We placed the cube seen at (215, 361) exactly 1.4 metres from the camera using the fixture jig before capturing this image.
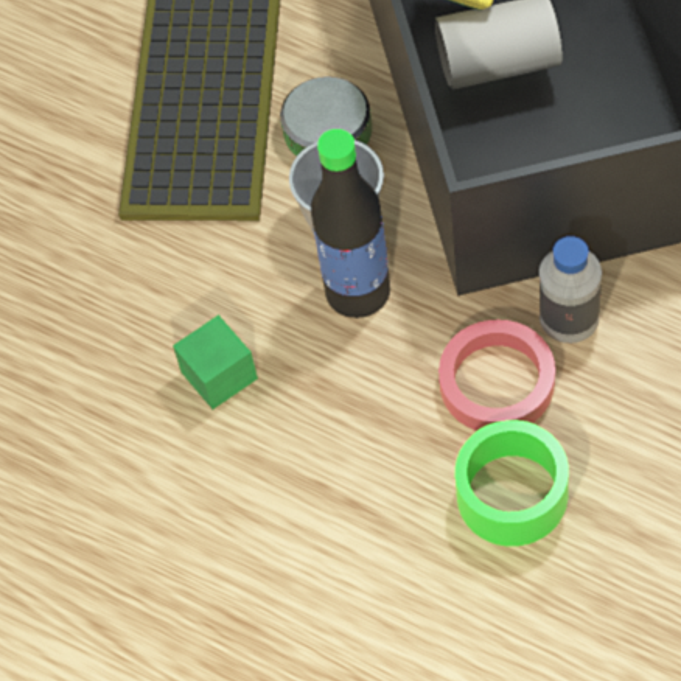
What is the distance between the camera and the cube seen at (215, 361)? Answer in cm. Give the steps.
Depth = 140.0 cm, as given
So the depth is 140.0 cm.
